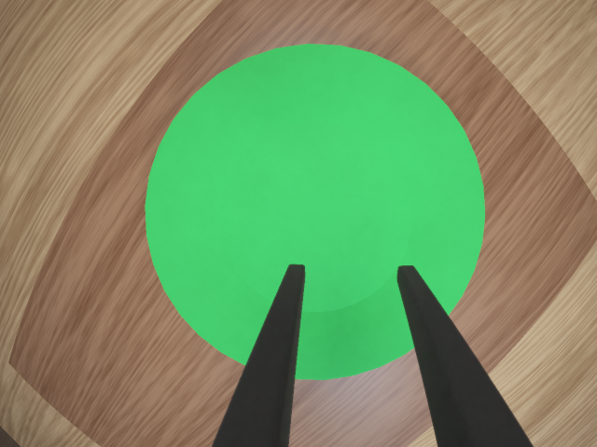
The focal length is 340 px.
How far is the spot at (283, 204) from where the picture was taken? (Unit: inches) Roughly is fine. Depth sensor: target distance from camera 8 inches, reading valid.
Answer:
8 inches
